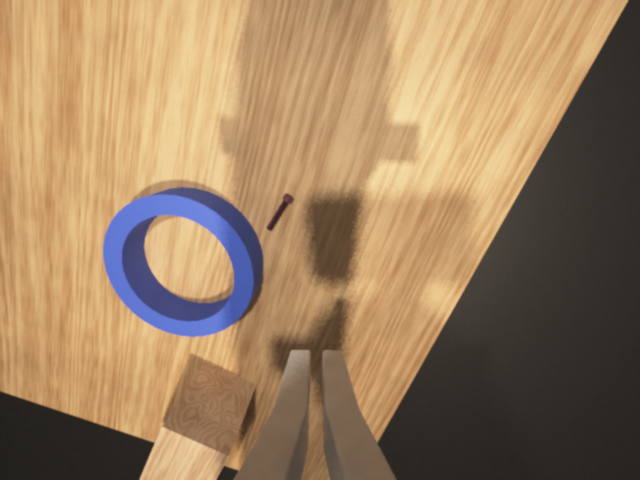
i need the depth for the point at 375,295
22.3 centimetres.

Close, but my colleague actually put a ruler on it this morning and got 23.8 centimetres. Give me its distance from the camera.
23.8 centimetres.

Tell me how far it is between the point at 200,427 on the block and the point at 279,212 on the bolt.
16.5 centimetres.

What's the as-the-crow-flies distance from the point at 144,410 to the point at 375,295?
25.5 centimetres.

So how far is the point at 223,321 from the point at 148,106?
15.5 centimetres.

